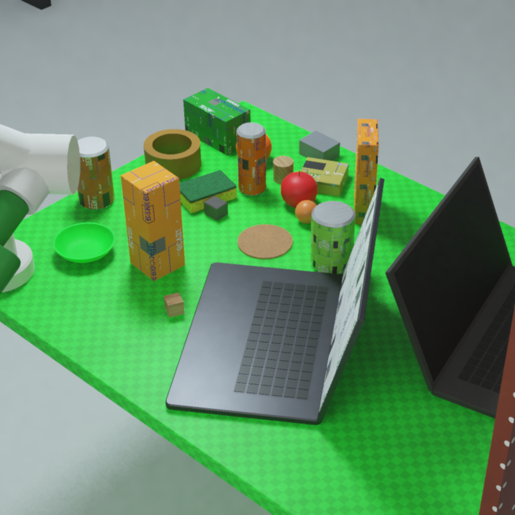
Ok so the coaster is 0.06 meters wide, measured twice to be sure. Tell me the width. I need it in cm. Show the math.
Real span ≈ 6.0 cm (as stated)
Answer: 6.0 cm
